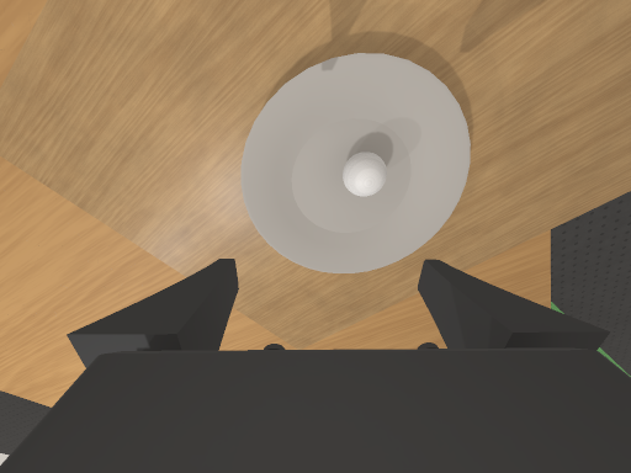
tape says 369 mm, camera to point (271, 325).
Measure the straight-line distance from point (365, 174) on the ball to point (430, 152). 72 mm
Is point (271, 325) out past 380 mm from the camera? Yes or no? no
